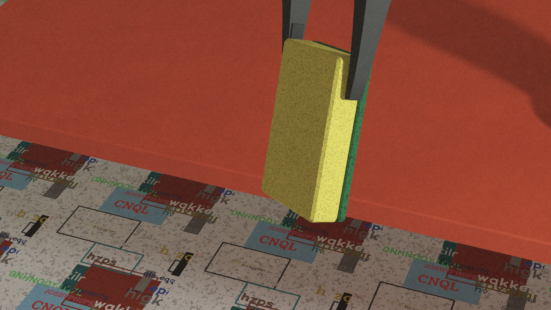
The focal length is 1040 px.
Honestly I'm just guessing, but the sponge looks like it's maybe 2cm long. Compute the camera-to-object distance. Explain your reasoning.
Actual span ≈ 11.7 cm
Endpoints: (299, 214), (329, 45)
Apparent span = sqrt((329 - 299)^2 + (214 - 45)^2) = 172 px
Depth = focal length * actual span / apparent span = 1040 * 11.7 / 172 = 70.7 cm
